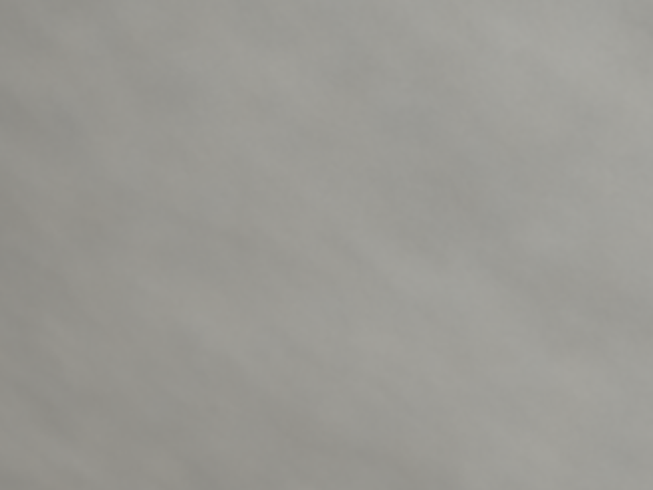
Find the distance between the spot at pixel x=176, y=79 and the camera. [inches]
19.7 inches
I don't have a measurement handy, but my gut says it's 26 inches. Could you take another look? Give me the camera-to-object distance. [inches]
19.7 inches
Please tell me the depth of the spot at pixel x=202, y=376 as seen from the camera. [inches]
23.2 inches
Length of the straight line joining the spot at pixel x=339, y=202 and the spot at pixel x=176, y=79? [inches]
1.3 inches
